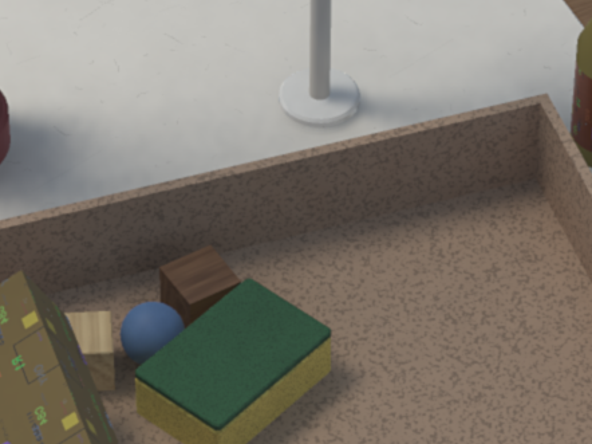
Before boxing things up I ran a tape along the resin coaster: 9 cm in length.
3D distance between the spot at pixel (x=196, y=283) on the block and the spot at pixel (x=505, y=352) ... 21 cm
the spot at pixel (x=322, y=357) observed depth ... 255 cm
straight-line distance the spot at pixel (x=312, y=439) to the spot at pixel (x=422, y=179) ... 23 cm
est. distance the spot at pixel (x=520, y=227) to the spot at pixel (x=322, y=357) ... 20 cm
